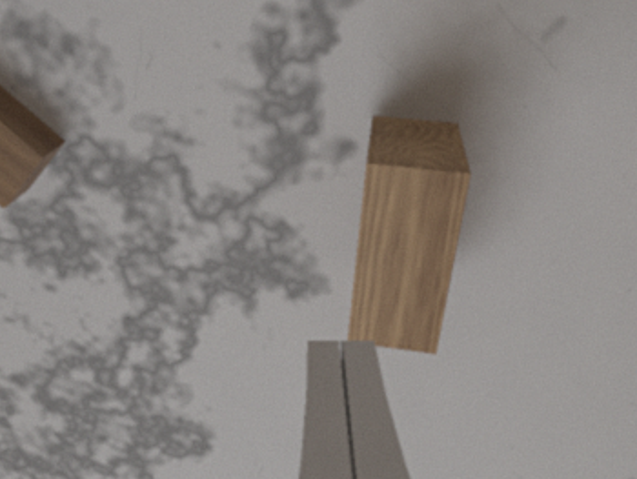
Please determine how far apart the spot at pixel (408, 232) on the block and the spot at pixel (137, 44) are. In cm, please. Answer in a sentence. It comes to 12.7cm.
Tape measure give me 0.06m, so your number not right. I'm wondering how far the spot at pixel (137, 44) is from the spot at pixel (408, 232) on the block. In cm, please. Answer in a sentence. I get 6cm.
